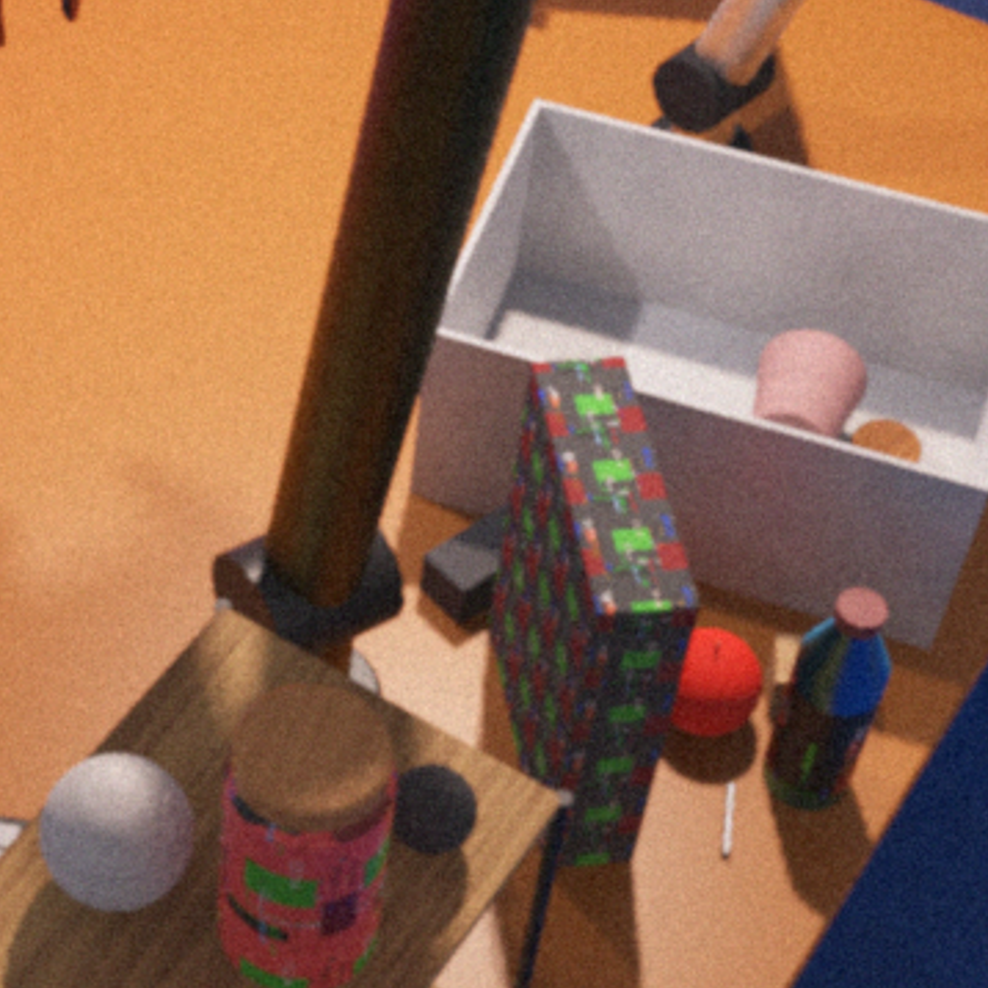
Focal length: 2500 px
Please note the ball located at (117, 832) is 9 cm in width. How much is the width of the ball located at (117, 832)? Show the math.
Physical size = 9.0 cm, as given
Answer: 9.0 cm
